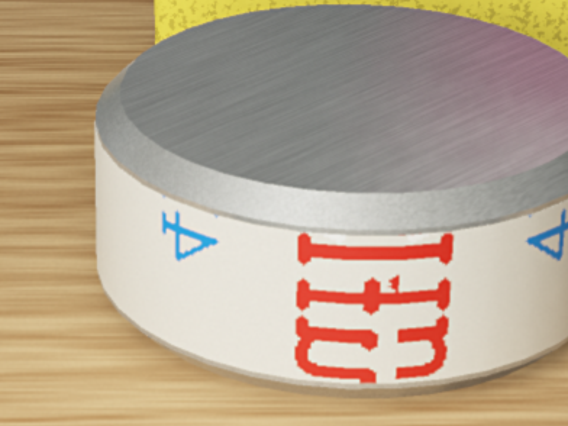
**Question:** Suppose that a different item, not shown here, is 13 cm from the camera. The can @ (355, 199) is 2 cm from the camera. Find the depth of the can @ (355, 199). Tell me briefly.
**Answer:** It looks closer to 37.9 cm, so I'd double-check that 2 cm.

